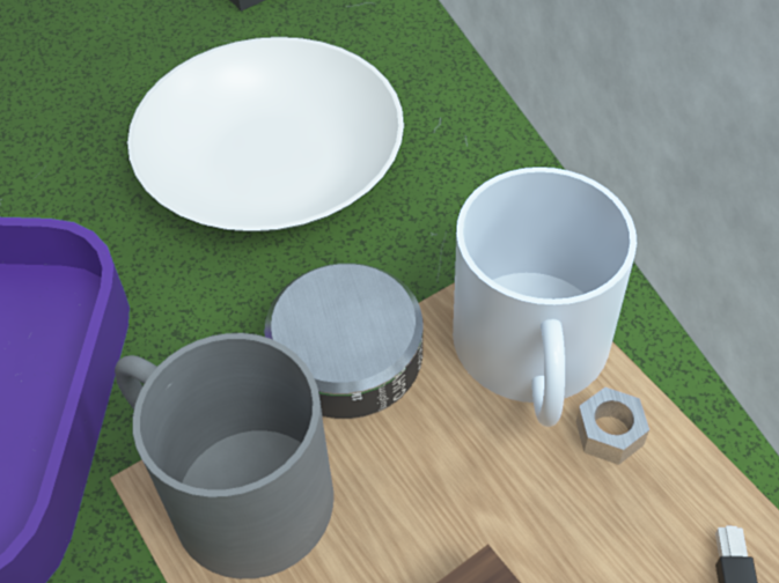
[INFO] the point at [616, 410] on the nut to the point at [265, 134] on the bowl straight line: 297 mm
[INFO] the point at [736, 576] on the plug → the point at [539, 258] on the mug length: 201 mm
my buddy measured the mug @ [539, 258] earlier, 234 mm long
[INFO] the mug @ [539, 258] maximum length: 234 mm
